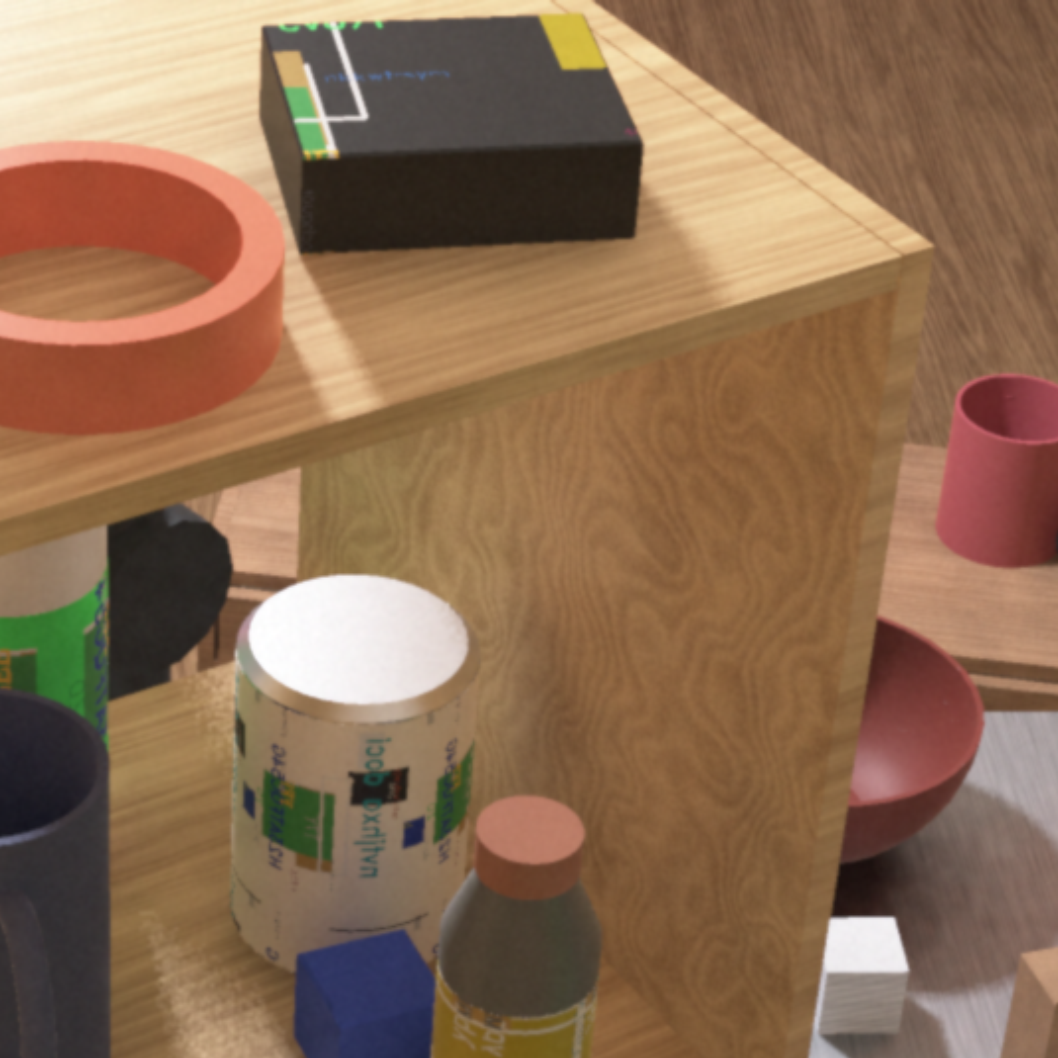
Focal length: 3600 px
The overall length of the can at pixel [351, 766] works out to 11.2 centimeters.
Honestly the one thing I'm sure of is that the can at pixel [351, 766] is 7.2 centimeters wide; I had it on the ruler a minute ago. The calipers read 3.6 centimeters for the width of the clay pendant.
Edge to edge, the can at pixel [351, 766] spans 7.2 centimeters.
